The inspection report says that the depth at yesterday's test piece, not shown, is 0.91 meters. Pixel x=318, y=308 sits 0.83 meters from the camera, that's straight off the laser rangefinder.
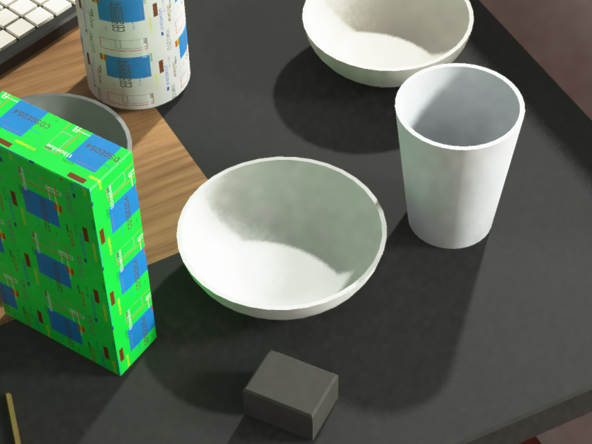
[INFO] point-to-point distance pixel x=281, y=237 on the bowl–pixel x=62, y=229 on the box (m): 0.178
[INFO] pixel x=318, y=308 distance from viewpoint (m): 0.83
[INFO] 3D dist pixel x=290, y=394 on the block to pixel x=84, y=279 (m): 0.128
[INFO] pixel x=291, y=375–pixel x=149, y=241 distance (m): 0.153
